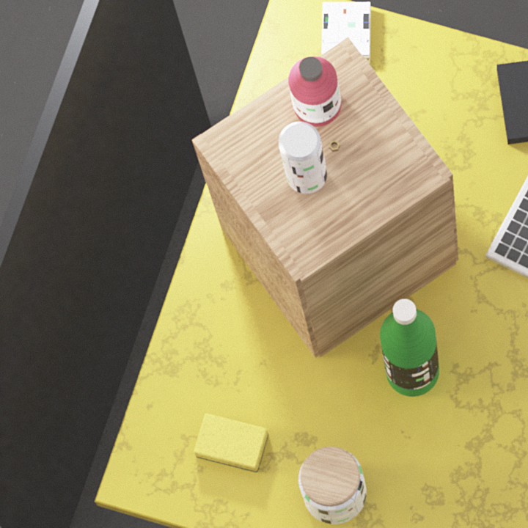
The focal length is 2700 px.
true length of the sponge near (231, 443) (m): 0.09
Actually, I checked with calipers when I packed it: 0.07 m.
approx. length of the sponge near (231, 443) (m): 0.07
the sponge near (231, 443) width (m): 0.05
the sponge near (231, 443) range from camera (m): 2.85
